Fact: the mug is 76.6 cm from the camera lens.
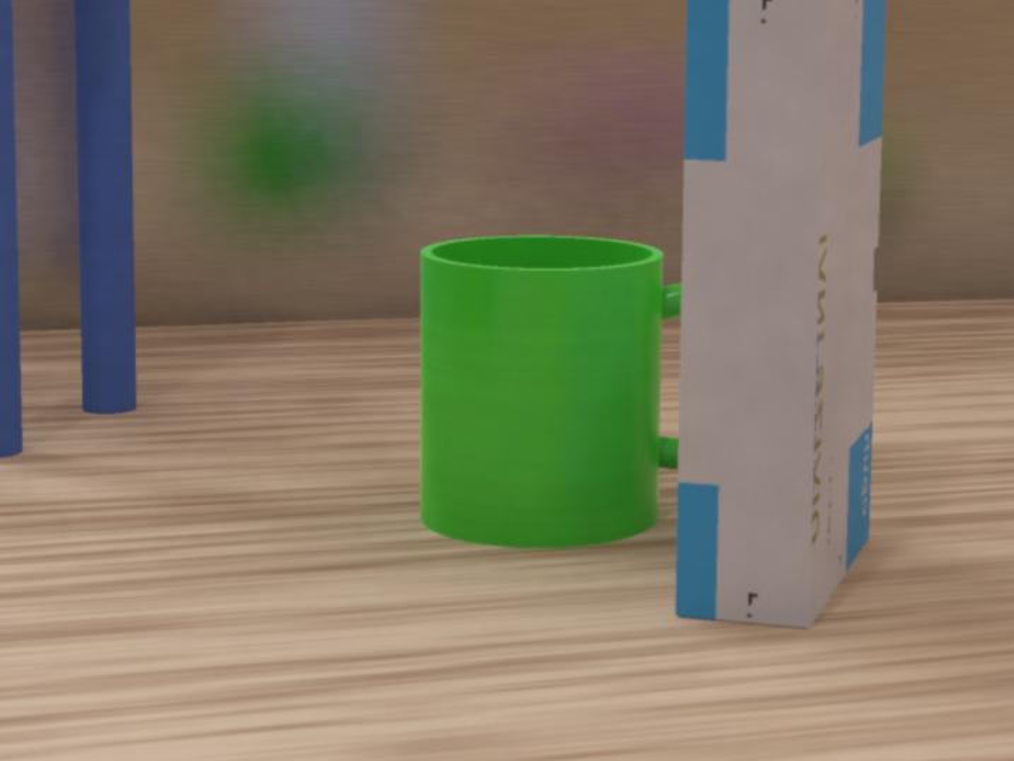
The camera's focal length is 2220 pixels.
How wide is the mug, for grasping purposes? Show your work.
Depth ≈ 76.6 cm (given)
Edge pixels: (420, 392), (659, 392)
Apparent size = 659 - 420 = 239 px
Actual size = depth × apparent size / focal length = 76.6 × 239 / 2220 = 8.2 cm
